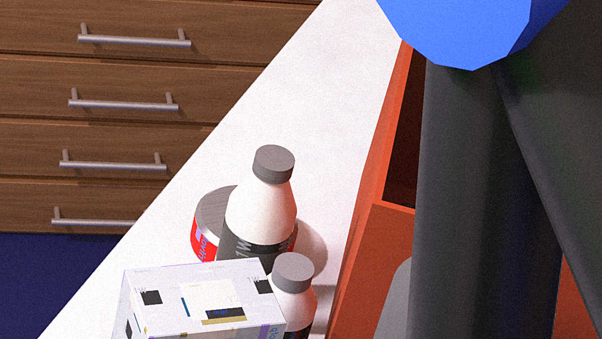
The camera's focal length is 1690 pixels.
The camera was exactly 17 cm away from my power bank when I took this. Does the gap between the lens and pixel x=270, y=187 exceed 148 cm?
No.
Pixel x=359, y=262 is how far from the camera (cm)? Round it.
116 cm.
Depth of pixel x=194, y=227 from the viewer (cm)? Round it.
136 cm.
